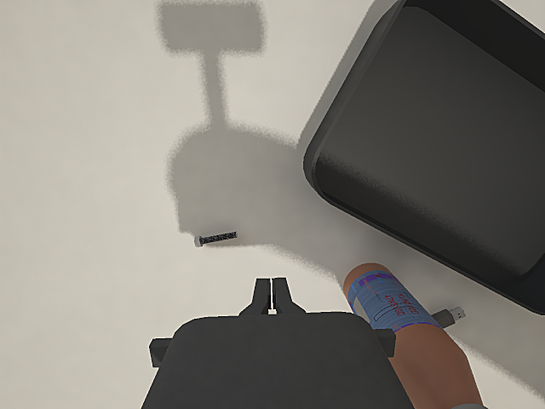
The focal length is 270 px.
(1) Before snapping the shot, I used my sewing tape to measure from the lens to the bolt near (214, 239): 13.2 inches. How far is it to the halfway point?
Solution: 6.6 inches
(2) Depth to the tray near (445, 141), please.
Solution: 12.5 inches
